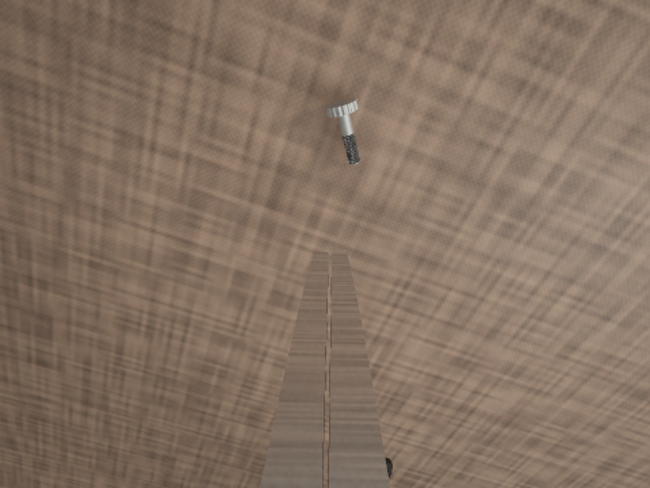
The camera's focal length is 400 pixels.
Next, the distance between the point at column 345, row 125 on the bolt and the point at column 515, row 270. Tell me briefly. Straight line: 12.4 cm.
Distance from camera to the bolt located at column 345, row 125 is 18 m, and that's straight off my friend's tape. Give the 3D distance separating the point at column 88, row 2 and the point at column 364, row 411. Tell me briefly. They're about 19.5 cm apart.
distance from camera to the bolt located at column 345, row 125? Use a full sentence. I think there's been a mix-up: it looks like 17.8 cm, not 18 m.
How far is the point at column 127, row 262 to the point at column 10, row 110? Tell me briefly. That's roughly 9.3 cm.
